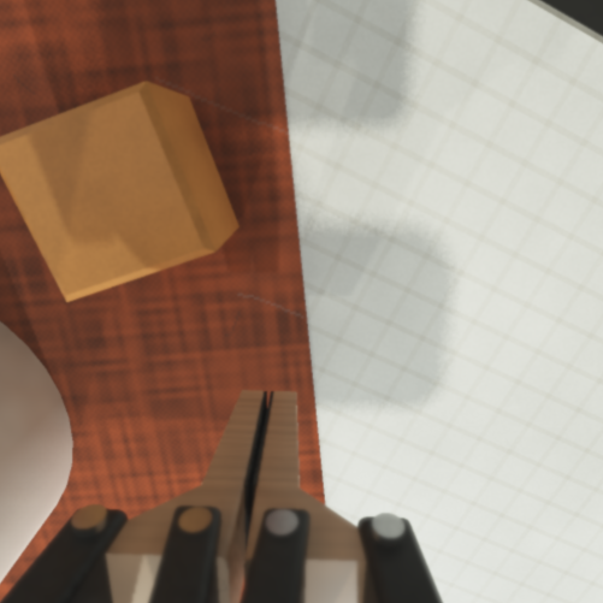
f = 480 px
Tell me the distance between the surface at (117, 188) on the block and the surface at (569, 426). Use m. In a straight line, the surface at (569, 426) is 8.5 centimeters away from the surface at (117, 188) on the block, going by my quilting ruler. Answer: 0.085
